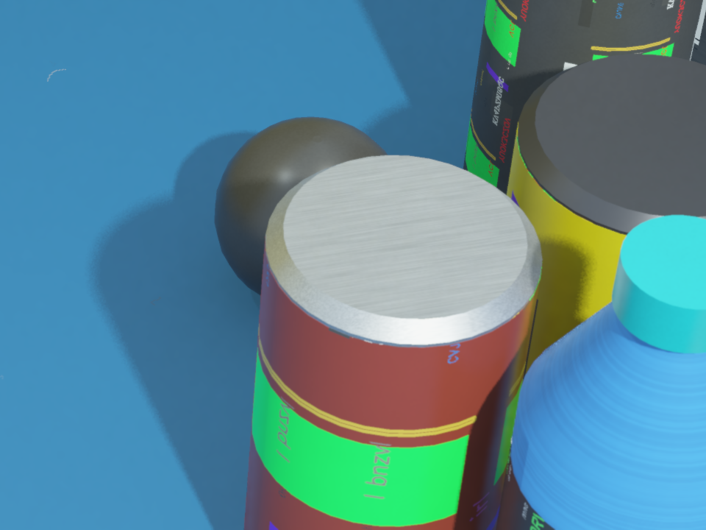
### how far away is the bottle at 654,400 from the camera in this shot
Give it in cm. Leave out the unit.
54.9

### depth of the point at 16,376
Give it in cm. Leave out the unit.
72.4

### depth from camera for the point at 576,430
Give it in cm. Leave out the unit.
55.8

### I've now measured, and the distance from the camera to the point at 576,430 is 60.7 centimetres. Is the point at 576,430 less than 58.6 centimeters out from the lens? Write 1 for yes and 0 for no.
0

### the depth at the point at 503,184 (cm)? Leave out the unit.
83.1

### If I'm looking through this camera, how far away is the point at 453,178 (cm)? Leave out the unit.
66.8

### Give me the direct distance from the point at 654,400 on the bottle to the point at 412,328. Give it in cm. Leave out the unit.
6.6

